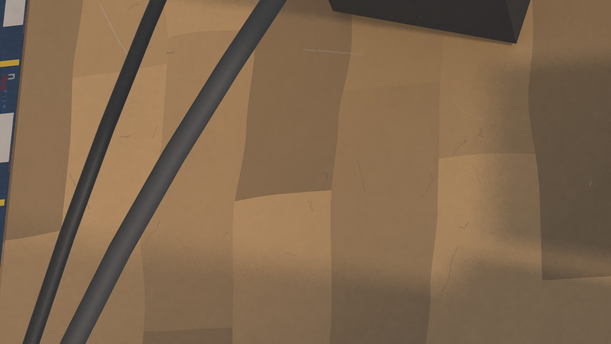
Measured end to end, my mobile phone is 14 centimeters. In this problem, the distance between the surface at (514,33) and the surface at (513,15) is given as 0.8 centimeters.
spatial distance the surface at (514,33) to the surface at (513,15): 0.8 centimeters.
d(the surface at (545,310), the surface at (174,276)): 12.3 centimeters.
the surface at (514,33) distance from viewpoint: 58.8 centimeters.
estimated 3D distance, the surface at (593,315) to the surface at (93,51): 20.6 centimeters.
